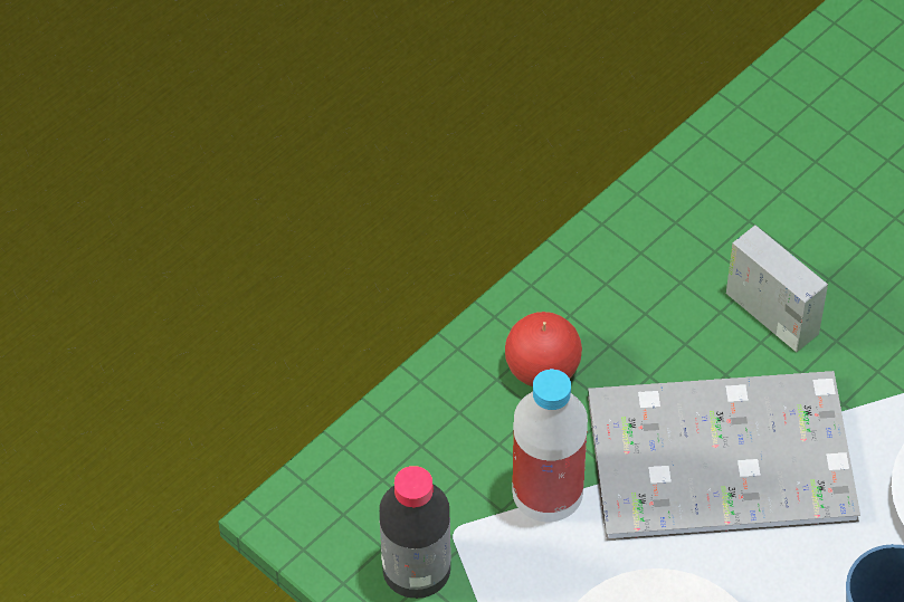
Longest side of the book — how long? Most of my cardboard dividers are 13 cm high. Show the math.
Depth ≈ 234.2 cm
Opposite edges: (597, 464), (847, 446)
Apparent size = √((847 - 597)² + (464 - 446)²) = 251 px
Focal length ≈ 2790 px
Actual size = depth × apparent size / focal length = 234.2 × 251 / 2790 = 21.1 cm
